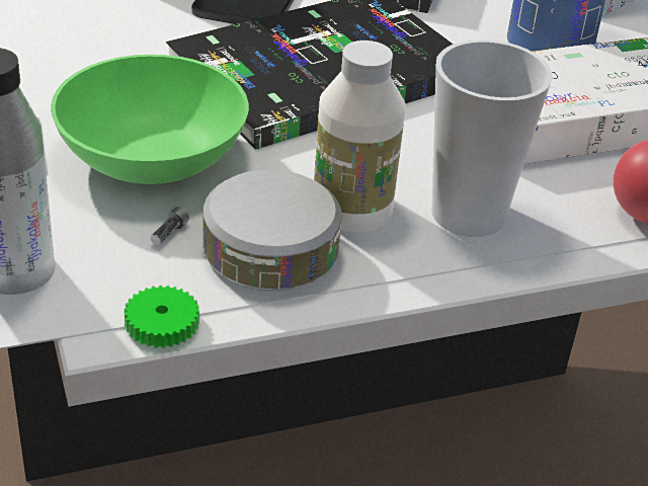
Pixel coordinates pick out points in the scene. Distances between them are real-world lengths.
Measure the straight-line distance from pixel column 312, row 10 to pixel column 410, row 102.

Estimated: 130 mm.

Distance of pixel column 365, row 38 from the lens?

I'd estimate 946 mm.

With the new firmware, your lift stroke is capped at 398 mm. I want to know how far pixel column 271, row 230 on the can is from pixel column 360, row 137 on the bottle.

Roughly 79 mm in a straight line.

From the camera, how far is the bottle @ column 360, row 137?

About 736 mm.

